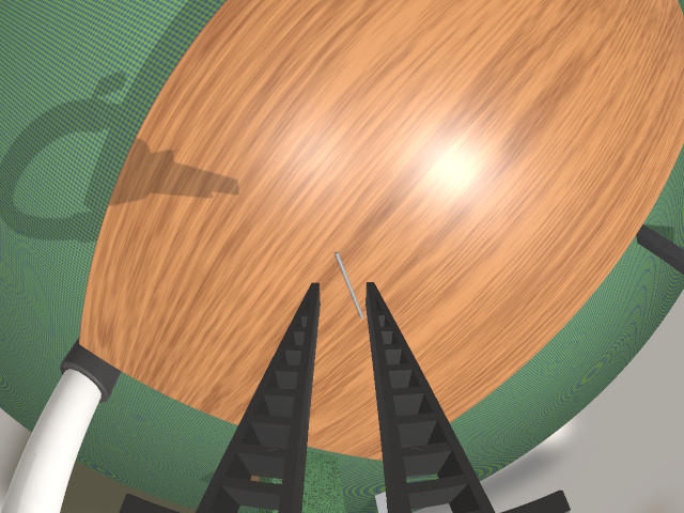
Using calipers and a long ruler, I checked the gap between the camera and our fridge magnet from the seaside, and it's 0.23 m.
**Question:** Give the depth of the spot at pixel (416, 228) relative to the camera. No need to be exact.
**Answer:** 0.25 m

